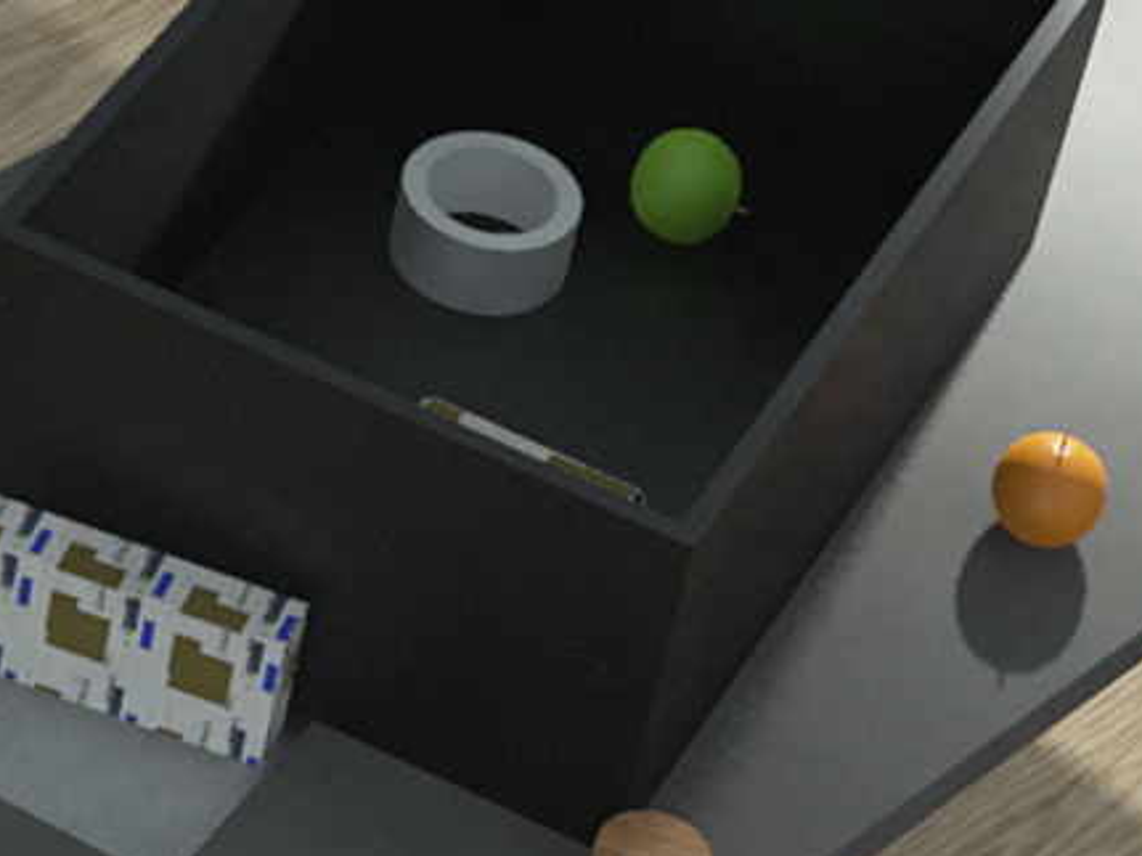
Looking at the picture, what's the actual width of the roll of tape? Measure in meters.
Around 0.1 metres, I'd say.
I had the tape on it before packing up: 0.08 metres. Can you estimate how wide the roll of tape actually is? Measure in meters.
0.08 metres wide.
